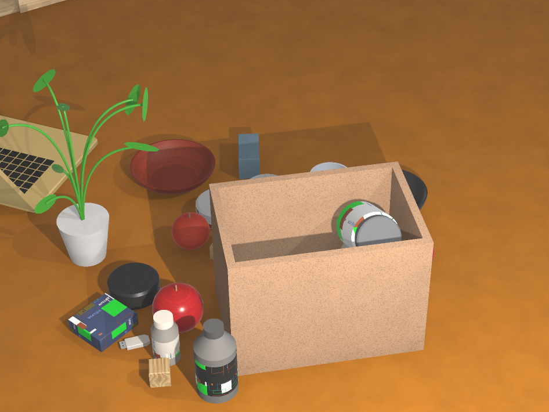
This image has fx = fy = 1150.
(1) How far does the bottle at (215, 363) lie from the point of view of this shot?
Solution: Roughly 1.66 m.
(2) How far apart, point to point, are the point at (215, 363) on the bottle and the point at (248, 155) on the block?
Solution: Roughly 0.56 m.
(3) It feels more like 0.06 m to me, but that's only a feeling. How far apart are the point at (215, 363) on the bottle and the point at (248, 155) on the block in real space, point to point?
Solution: Roughly 0.56 m.
